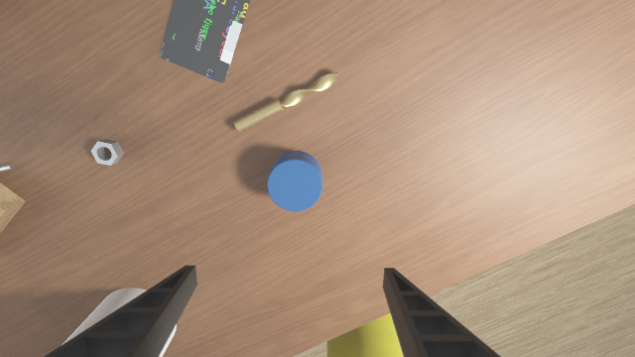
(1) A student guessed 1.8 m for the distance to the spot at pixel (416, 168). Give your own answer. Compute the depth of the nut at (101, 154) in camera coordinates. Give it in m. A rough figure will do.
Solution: 0.29 m.
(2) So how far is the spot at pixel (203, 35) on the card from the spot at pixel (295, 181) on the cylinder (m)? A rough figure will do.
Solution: 0.13 m.
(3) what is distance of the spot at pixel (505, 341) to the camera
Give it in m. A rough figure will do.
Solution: 1.53 m.
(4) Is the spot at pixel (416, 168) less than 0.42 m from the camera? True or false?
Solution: True.
